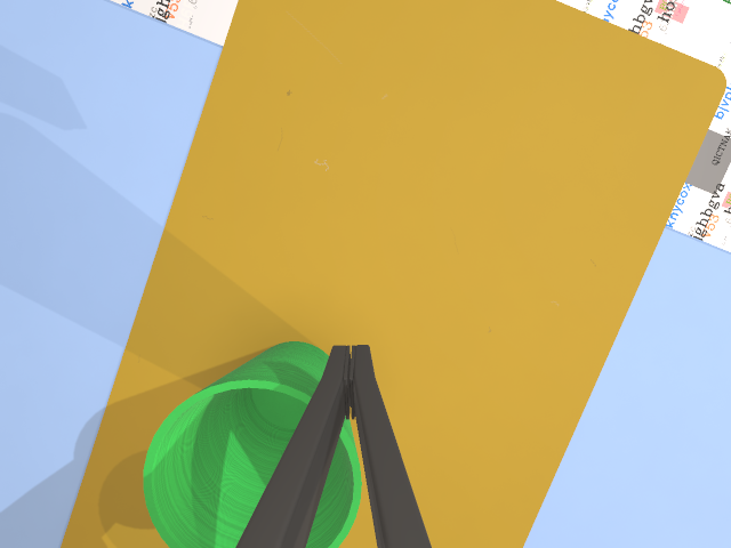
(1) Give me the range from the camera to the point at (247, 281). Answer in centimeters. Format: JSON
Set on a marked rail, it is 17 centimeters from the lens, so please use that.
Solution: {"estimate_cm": 17}
